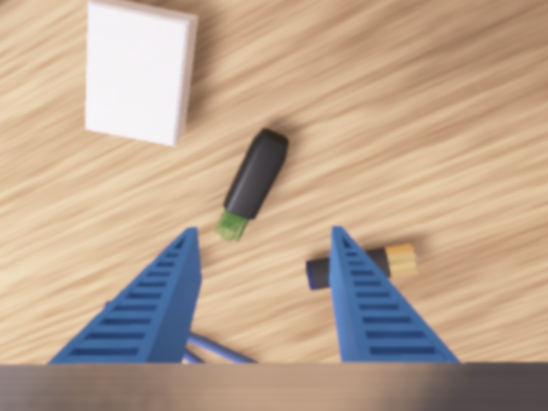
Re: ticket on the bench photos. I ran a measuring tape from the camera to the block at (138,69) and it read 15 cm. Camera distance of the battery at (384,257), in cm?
19
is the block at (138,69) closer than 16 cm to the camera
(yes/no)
yes
